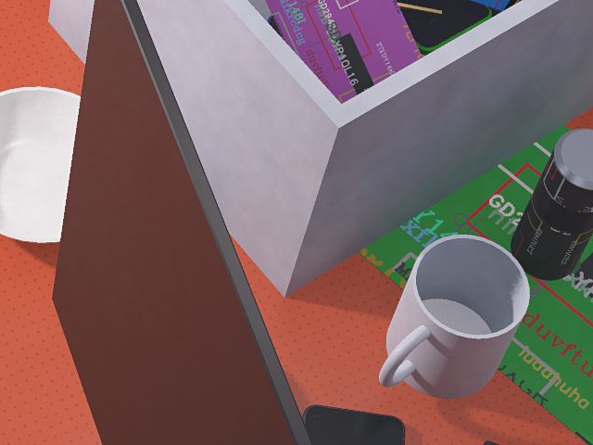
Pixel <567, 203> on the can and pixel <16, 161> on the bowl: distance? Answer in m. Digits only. 0.41
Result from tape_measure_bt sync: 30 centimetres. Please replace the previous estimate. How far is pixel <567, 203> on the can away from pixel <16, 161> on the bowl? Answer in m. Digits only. 0.3
